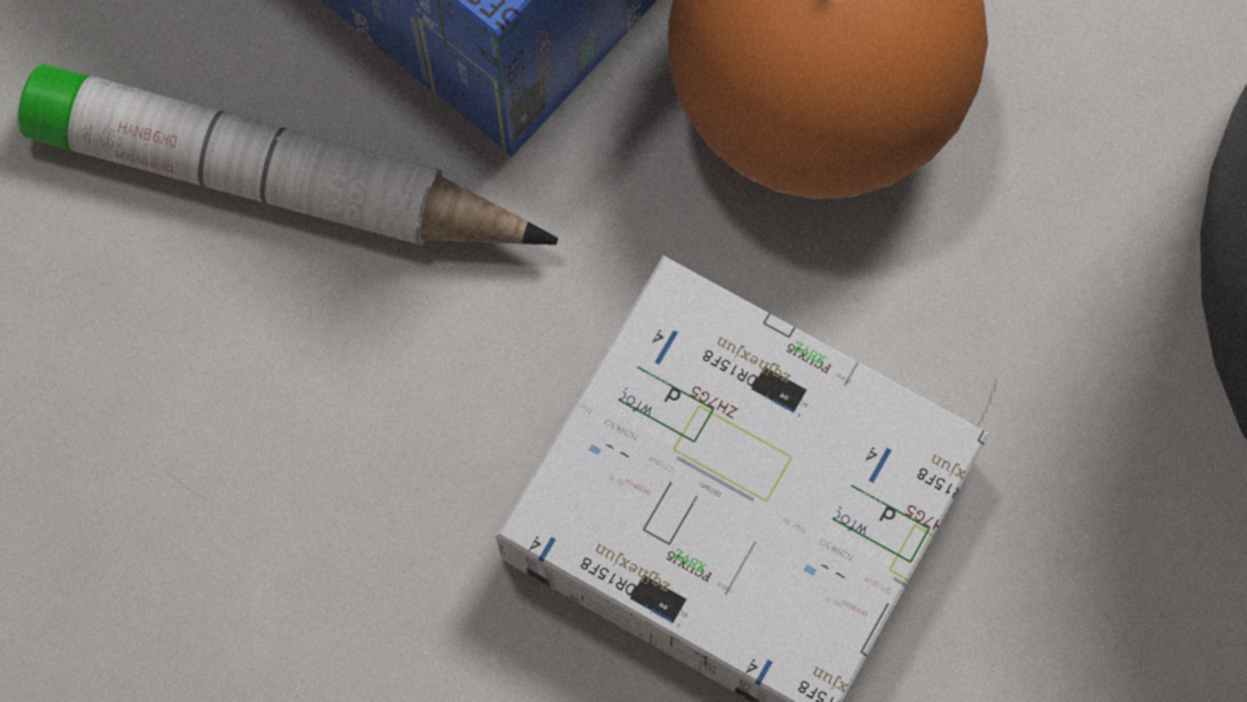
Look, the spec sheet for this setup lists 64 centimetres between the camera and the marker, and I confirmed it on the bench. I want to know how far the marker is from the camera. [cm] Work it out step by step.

Depth = 64.0 cm (your figure)
So the depth is 64.0 cm.
